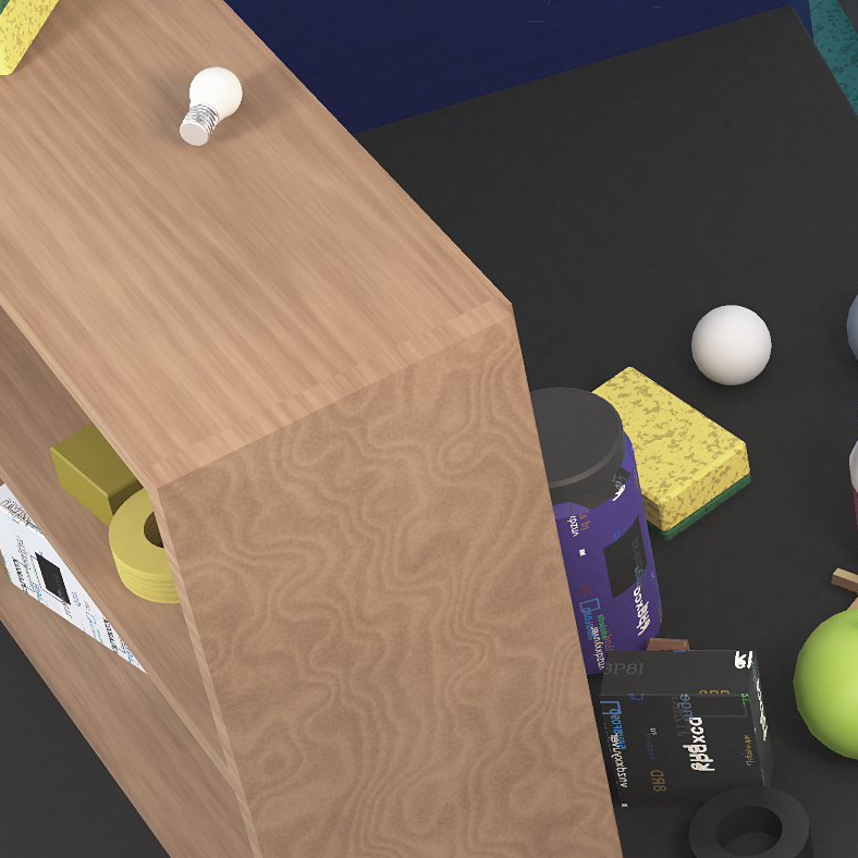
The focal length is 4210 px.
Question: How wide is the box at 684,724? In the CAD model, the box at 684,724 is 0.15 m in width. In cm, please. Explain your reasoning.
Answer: True size = 15.0 cm (from the question)
Answer: 15.0 cm
